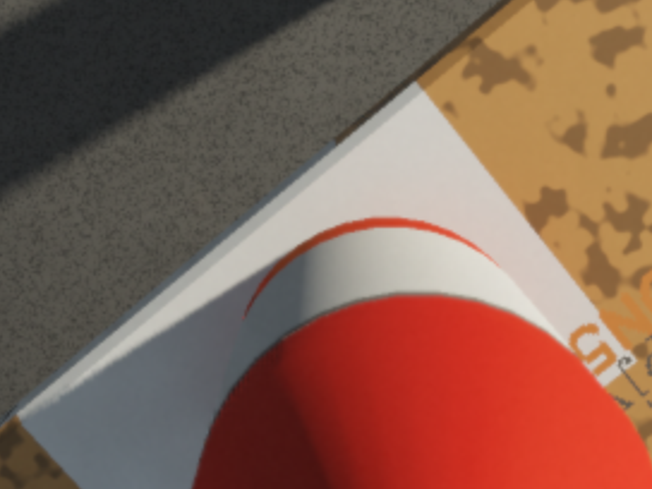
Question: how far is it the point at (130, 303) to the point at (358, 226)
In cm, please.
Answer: ~88 cm

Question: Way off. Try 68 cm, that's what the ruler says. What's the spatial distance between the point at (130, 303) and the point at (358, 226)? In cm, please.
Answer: 68 cm

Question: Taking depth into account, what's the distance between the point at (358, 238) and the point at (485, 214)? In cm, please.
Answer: ~2.5 cm

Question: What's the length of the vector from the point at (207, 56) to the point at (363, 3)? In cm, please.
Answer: ~10.2 cm

